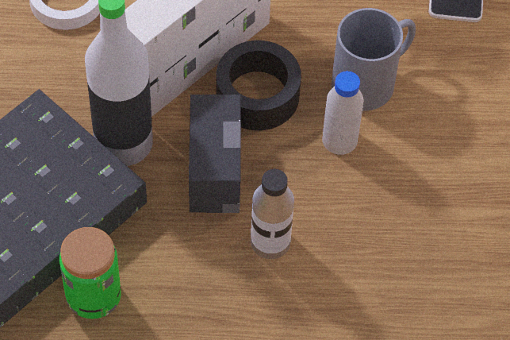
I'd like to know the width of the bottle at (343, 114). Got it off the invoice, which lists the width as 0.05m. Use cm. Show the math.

Physical size = 5.0 cm, as given
Answer: 5.0 cm
